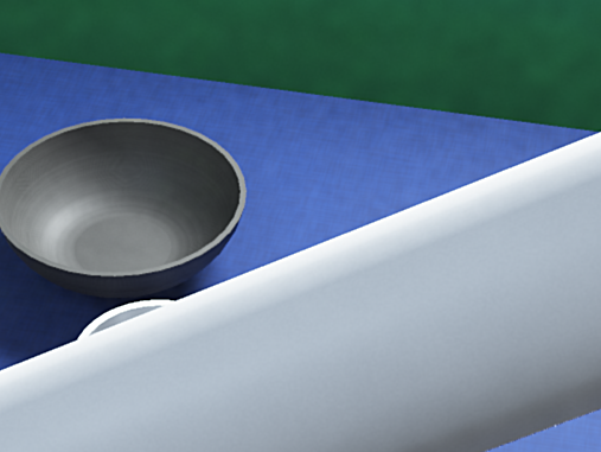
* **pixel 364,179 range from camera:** 1006 mm.
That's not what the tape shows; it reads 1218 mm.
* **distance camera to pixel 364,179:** 1218 mm.
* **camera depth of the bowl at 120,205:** 1183 mm.
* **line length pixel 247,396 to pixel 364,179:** 794 mm.
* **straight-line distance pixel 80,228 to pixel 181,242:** 69 mm.
